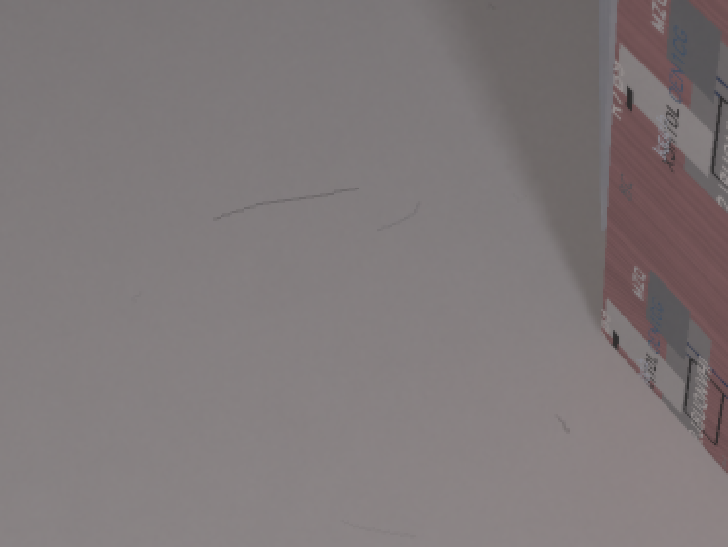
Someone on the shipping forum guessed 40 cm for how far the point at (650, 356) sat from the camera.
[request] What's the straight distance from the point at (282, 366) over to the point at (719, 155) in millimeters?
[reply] 146 mm
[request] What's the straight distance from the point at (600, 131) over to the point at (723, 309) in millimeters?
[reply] 118 mm
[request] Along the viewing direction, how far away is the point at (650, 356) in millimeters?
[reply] 452 mm
